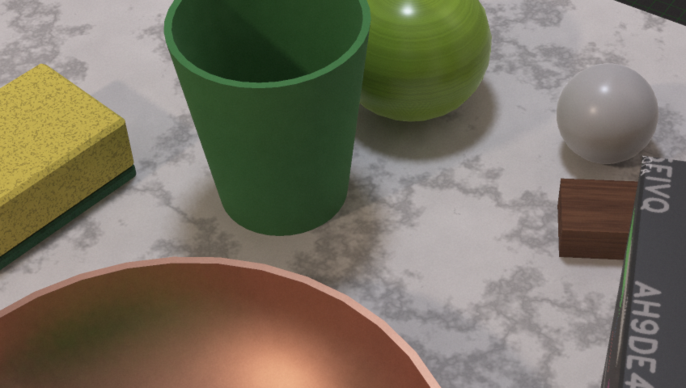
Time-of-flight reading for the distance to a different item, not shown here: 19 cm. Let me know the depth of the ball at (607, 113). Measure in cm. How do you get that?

Real size ≈ 4.2 cm
Edges: (556, 113), (658, 113)
Apparent size = 658 - 556 = 102 px
Focal length ≈ 1290 px
Depth = focal length * real size / apparent size = 1290 * 4.2 / 102 = 53.1 cm
